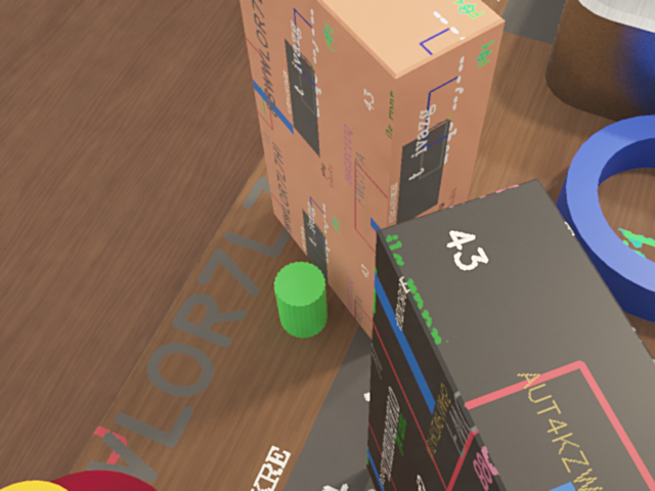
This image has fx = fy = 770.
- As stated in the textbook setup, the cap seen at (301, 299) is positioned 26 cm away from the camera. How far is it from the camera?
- 26 cm
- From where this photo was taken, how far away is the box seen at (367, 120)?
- ~18.3 cm
